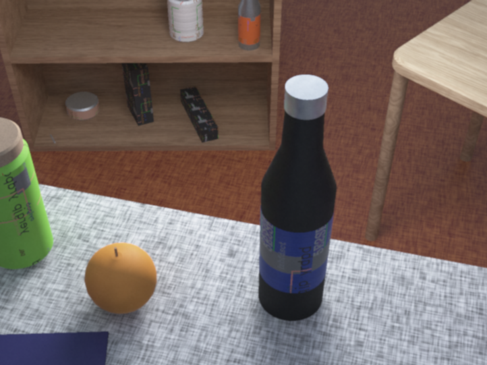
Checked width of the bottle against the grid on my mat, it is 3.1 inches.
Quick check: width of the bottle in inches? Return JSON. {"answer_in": 3.1}
